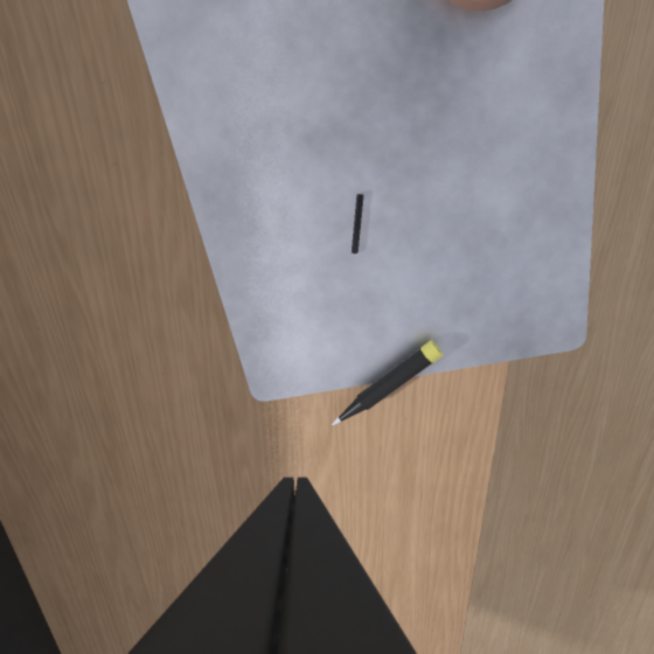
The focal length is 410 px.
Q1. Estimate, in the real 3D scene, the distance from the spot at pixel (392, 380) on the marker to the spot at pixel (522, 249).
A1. 6.6 inches

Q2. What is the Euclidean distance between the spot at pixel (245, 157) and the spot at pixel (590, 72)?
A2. 10.8 inches

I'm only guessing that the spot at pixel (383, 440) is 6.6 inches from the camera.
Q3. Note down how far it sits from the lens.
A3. 17.6 inches

